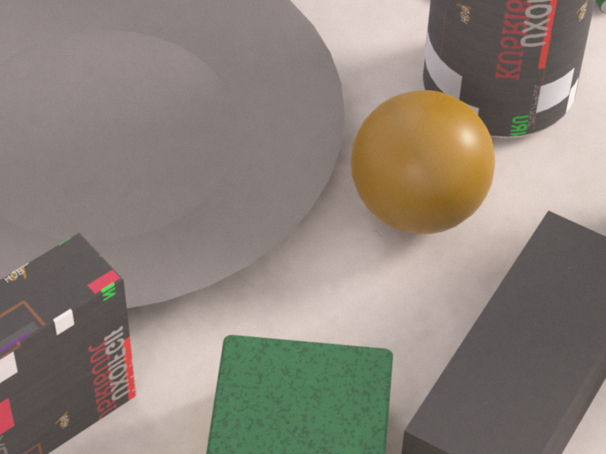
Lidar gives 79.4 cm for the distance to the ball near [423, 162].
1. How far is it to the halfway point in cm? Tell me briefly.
Going by the figure you gave, it's 39.7 cm.
